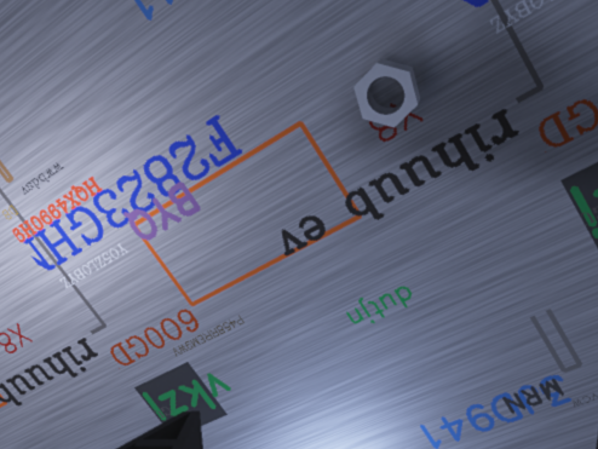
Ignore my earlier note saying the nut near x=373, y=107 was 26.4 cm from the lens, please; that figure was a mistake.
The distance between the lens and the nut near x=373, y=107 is 19.4 cm.
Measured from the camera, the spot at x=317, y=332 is 23.5 cm away.
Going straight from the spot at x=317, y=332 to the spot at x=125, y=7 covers 12 cm.
